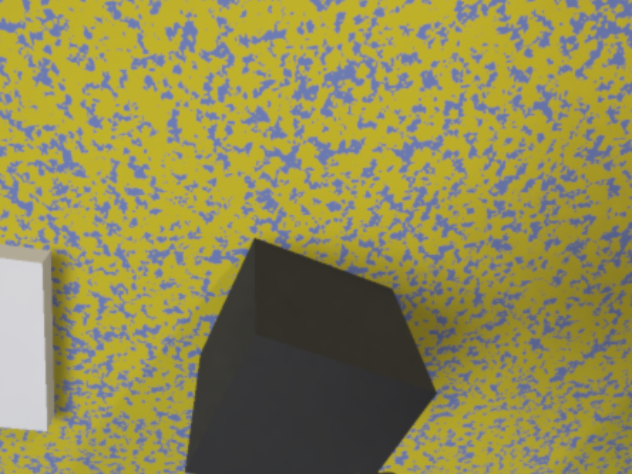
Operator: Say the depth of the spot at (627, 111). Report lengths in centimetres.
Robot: 20.3
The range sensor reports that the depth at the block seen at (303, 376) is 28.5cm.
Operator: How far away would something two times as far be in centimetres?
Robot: 57
